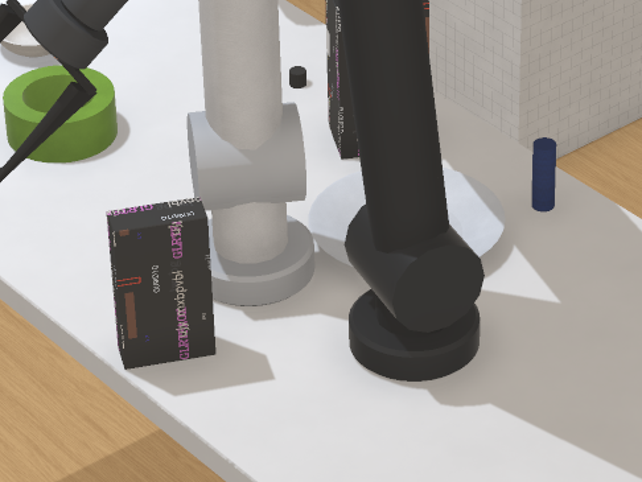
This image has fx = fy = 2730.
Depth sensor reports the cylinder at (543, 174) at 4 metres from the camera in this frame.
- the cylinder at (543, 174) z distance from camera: 4 metres
